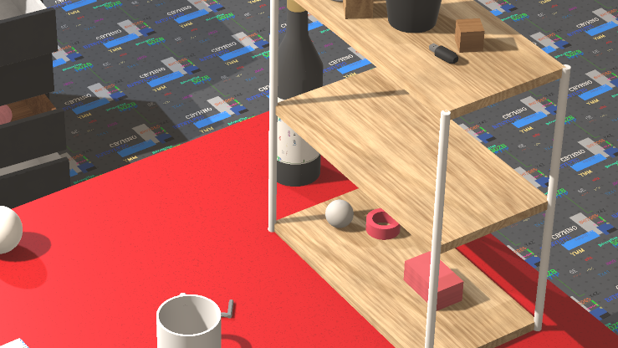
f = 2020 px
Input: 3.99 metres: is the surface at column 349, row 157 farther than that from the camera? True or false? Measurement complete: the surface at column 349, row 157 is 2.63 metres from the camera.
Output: false
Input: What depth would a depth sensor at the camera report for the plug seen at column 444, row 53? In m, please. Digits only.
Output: 2.44
